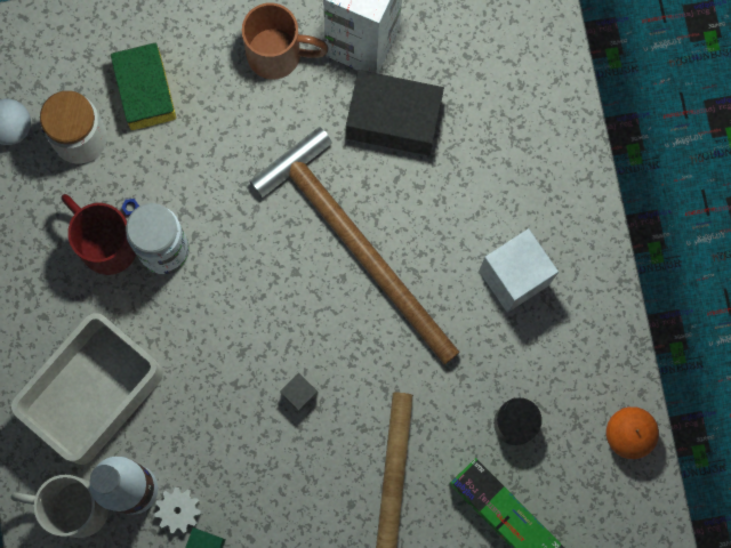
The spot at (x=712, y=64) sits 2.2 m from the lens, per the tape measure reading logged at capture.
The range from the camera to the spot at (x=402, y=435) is 1.55 m.
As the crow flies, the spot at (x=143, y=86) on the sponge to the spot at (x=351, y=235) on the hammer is 0.25 m.
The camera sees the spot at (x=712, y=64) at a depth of 2.2 m.
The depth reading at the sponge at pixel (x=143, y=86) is 1.6 m.
